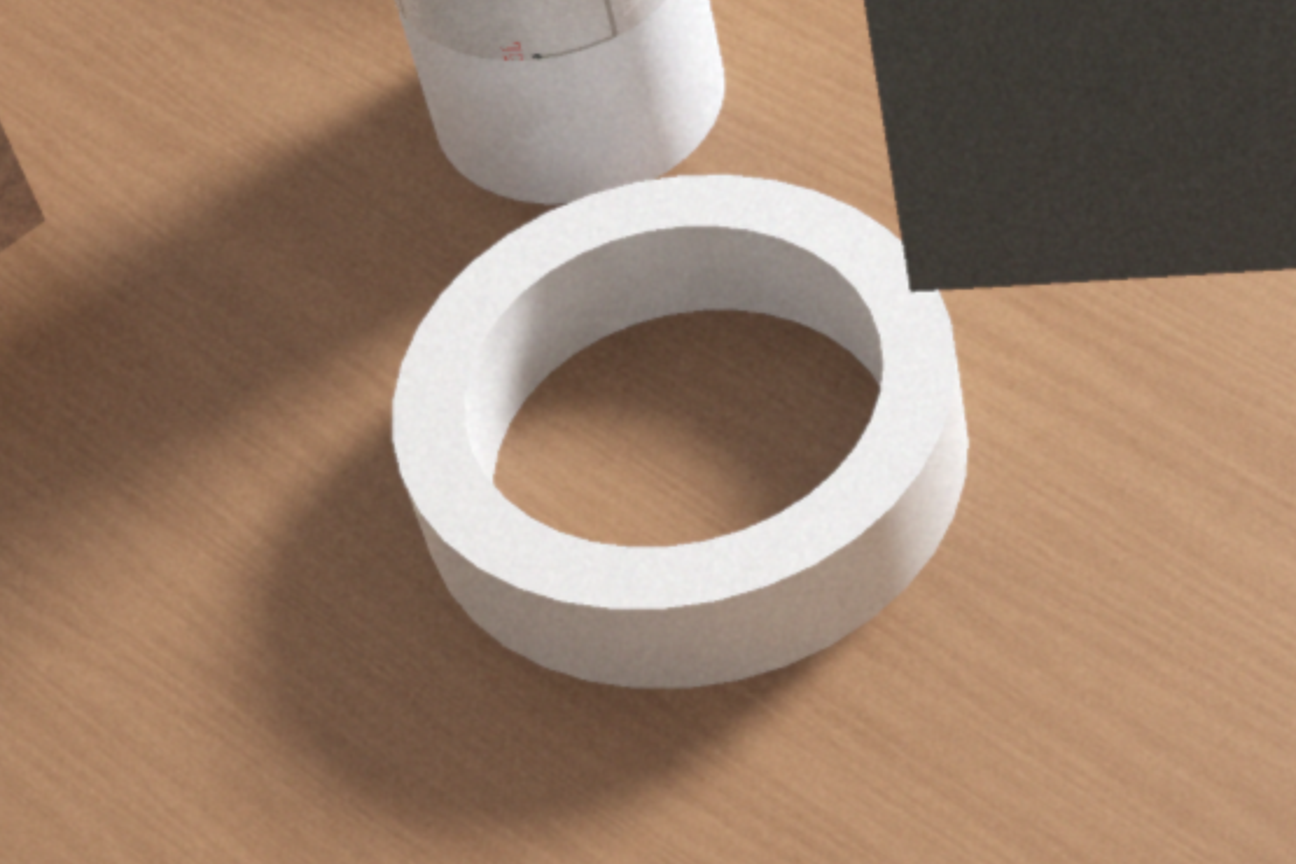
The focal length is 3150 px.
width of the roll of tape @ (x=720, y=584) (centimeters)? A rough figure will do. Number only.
10

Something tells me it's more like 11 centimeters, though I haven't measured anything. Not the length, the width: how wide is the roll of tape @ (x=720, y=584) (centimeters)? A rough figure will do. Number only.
10

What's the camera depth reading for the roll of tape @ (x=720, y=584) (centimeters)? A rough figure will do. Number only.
54

